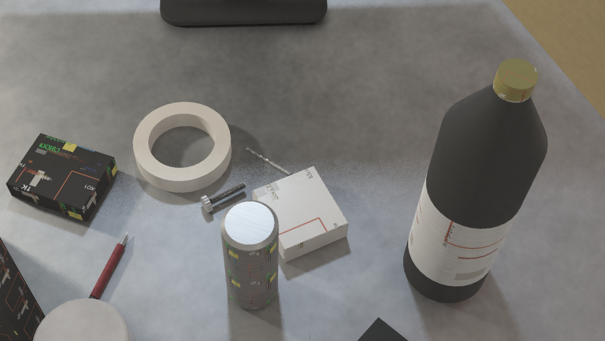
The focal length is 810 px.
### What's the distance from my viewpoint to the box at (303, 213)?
approximately 86 centimeters

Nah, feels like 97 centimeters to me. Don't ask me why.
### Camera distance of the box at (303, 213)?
approximately 86 centimeters

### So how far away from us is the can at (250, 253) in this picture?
approximately 72.3 centimeters

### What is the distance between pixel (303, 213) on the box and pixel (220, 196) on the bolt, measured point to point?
approximately 9.6 centimeters

